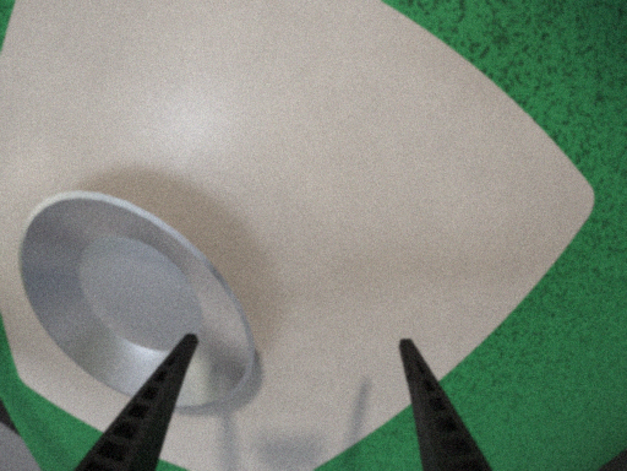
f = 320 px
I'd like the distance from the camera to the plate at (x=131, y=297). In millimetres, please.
155
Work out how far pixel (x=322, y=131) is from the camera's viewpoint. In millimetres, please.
119
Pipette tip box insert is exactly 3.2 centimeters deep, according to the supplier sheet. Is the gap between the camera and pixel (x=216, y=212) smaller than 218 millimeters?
yes
